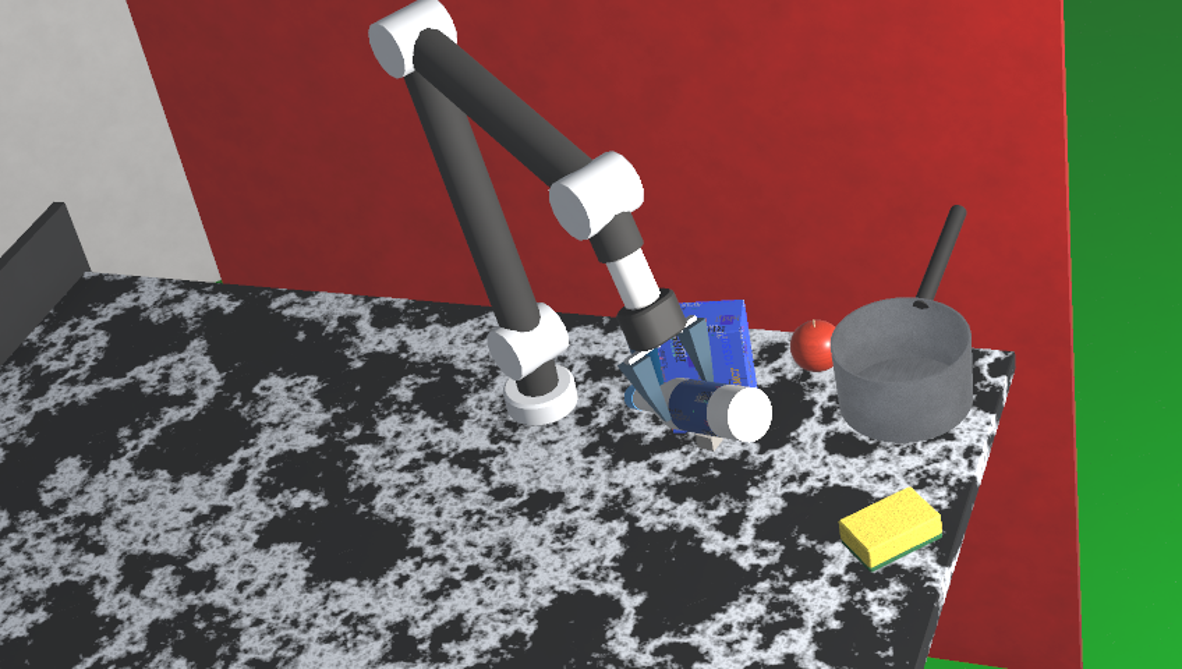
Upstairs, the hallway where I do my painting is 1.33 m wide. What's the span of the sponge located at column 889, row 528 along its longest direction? approx. 0.11 m
